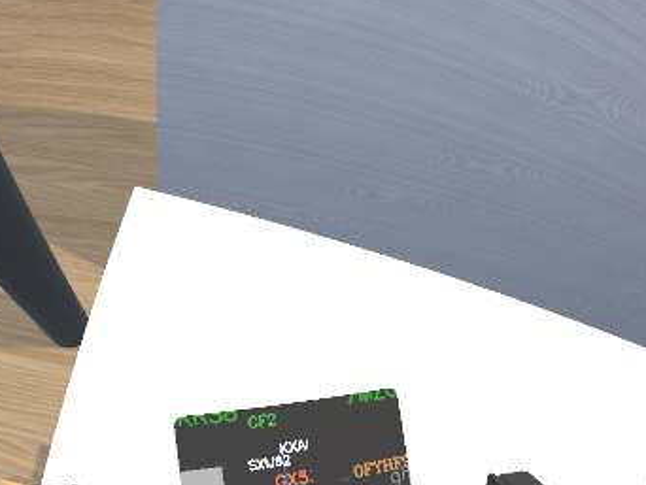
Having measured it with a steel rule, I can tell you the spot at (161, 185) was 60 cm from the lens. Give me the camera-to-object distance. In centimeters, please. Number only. 60
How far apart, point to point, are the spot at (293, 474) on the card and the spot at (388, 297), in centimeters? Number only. 8
